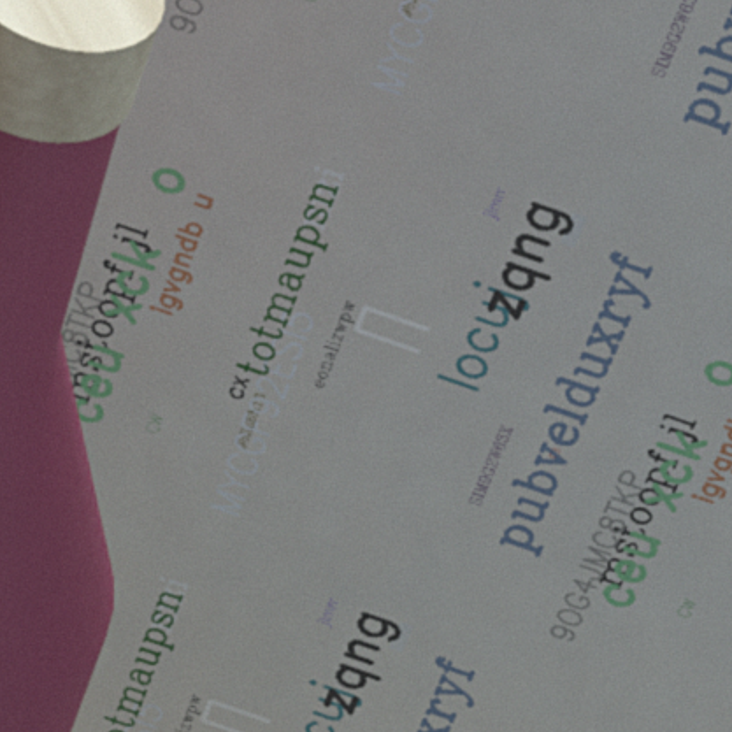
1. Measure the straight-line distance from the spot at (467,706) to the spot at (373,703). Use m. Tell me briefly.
About 0.018m, straight-line.
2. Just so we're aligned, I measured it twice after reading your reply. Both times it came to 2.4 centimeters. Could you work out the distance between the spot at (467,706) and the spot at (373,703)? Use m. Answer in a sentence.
I get 0.024m.
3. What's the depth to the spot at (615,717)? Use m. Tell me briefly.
Depth: 1.285m.
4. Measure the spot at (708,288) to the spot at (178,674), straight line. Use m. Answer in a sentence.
I get 0.188m.
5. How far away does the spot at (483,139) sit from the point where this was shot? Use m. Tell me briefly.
1.183m.
